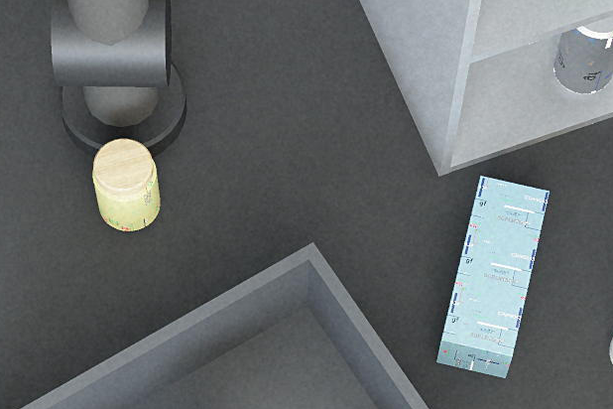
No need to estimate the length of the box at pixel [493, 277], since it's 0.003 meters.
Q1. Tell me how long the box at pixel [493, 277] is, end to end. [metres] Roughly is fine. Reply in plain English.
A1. 0.003 meters can't be right. It looks like about 0.2 meters.

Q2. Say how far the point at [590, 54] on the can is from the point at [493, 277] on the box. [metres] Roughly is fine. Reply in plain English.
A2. Roughly 0.3 meters in a straight line.

